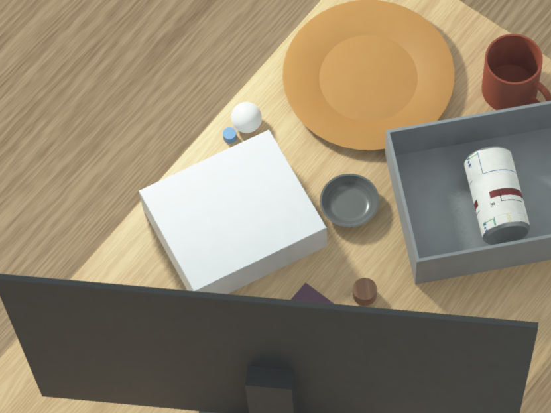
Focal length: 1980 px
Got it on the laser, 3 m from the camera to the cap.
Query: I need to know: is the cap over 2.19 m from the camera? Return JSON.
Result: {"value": true}
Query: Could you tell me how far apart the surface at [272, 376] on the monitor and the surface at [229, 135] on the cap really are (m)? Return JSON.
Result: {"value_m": 0.58}
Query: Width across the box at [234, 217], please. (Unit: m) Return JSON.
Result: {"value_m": 0.22}
